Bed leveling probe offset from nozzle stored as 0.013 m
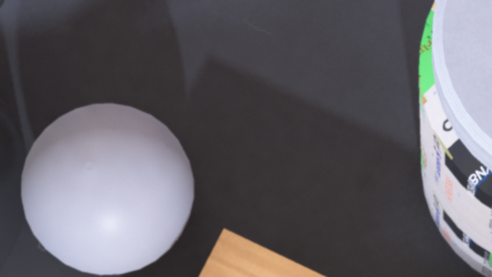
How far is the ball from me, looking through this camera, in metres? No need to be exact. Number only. 0.37
